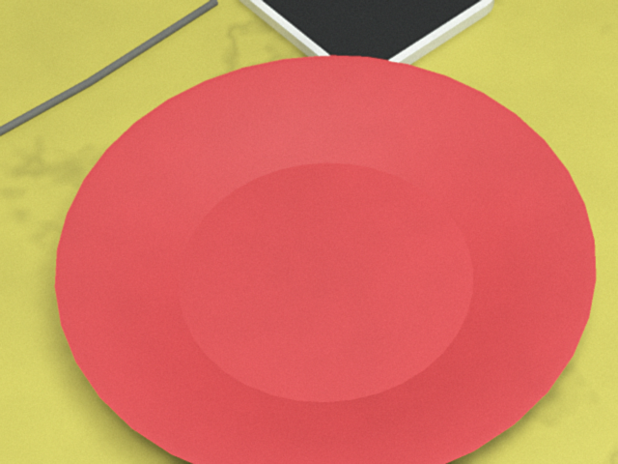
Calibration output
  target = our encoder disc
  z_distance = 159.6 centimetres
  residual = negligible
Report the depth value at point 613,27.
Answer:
roughly 49 centimetres
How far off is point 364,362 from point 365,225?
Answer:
roughly 5.3 centimetres
